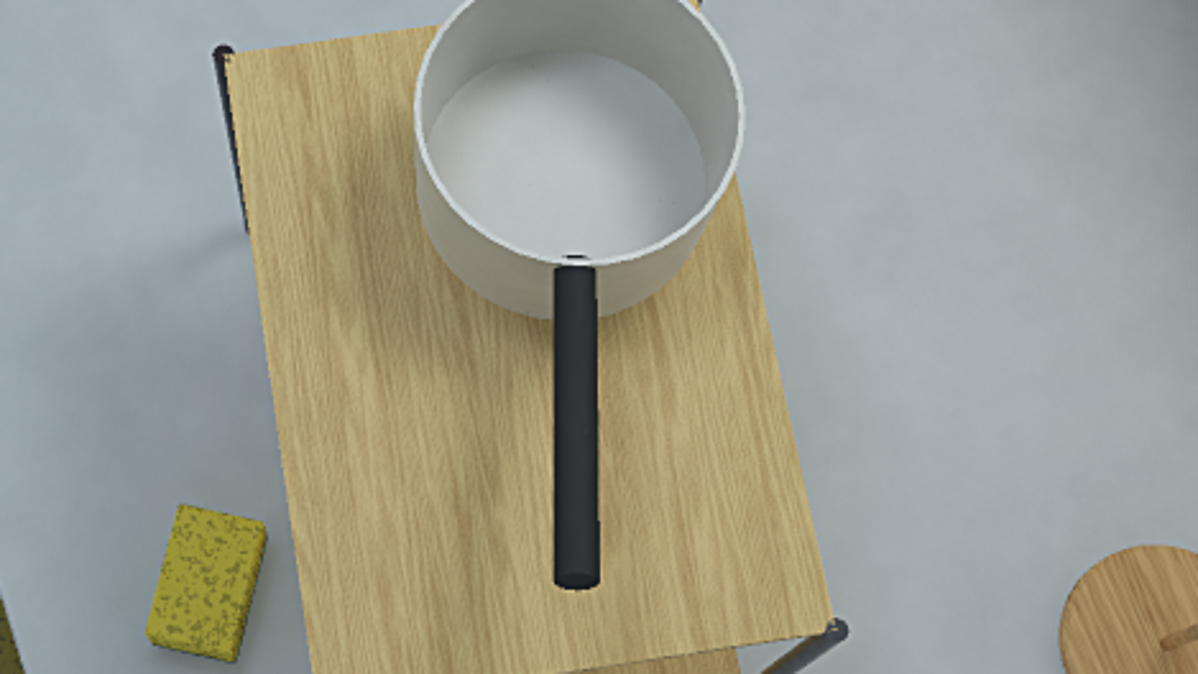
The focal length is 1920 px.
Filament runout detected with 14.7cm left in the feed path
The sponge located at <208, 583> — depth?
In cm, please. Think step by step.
True size ≈ 9.2 cm
Opposite edges: (189, 651), (223, 515)
Apparent size = √((223 − 189)² + (651 − 515)²) = 140 px
Depth = focal length × true size ÷ apparent size = 1920 × 9.2 ÷ 140 = 126.2 cm
